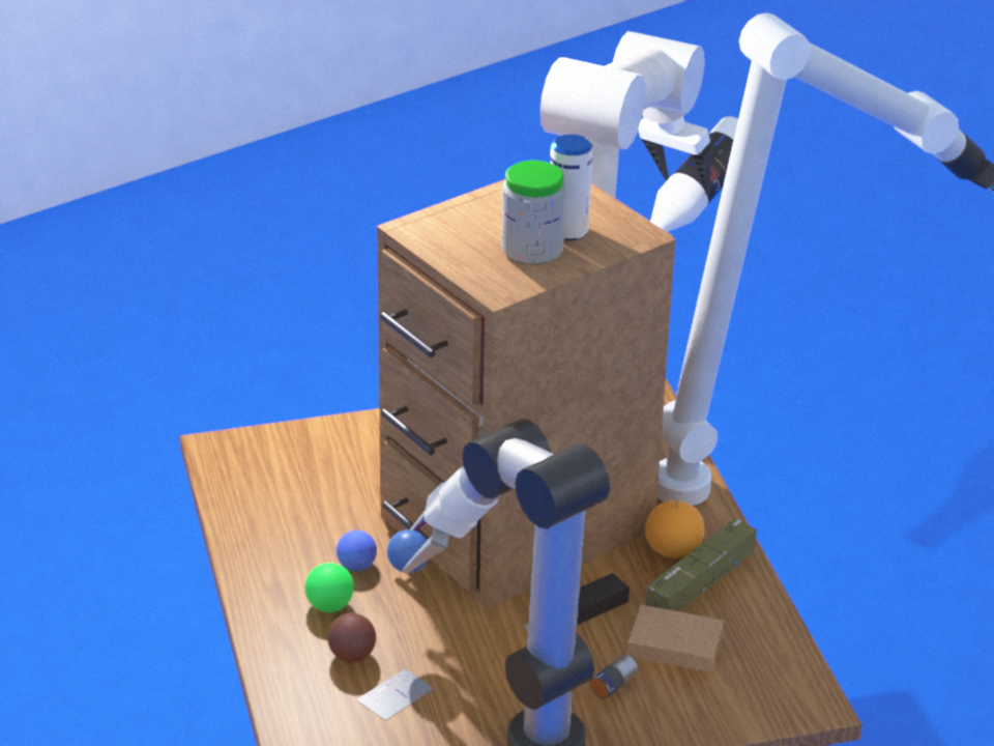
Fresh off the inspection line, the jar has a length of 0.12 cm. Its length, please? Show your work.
0.12 cm can't be right, so I'll go by the picture.
Distance ≈ 299.8 cm
Endpoints: (532, 263), (534, 161)
Size in pixels = √((534 - 532)² + (263 - 161)²) = 102 px
Focal length ≈ 2340 px
Physical size = distance · size in pixels / focal length = 299.8 · 102 / 2340 = 13.1 cm
